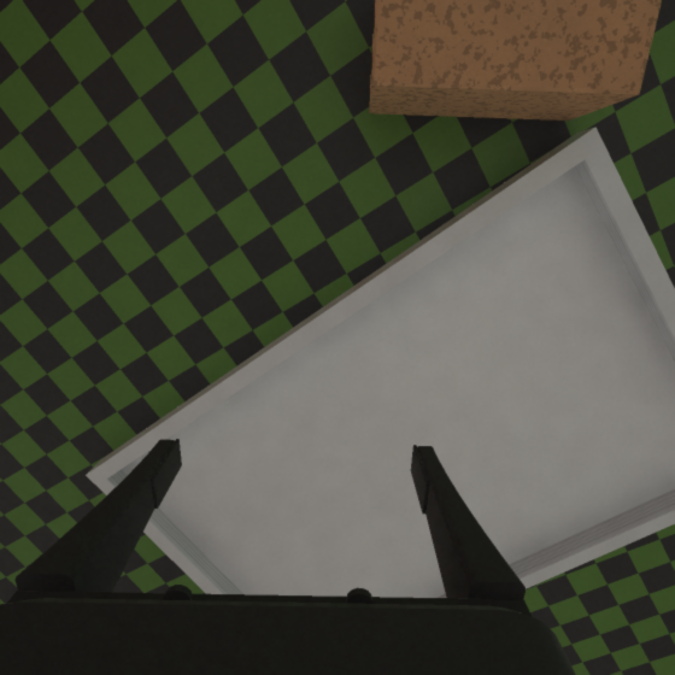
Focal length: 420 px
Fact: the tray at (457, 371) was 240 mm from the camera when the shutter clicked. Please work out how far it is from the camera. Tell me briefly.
Based on your figure, 240 mm.
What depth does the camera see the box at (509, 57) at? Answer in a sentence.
The depth is 146 mm.
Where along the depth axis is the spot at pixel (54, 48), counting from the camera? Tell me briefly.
Depth: 202 mm.
